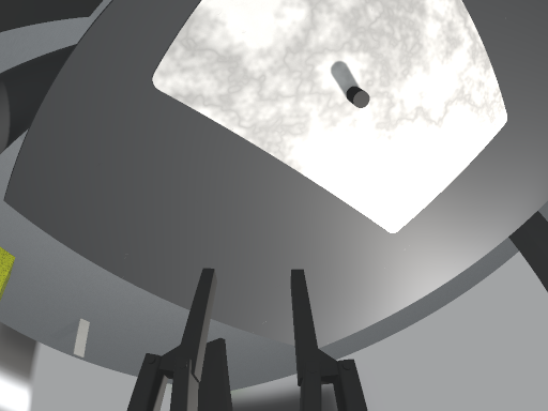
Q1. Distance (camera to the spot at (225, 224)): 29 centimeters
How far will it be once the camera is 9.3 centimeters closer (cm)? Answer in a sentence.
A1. That comes to 19.7 centimeters.

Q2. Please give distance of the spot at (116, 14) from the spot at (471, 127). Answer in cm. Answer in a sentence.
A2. As the crow flies, the spot at (116, 14) to the spot at (471, 127) is 39.3 centimeters.

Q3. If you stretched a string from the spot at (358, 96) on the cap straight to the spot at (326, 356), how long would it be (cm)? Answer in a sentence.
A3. A straight line from the spot at (358, 96) on the cap to the spot at (326, 356) would be 19.3 centimeters long.

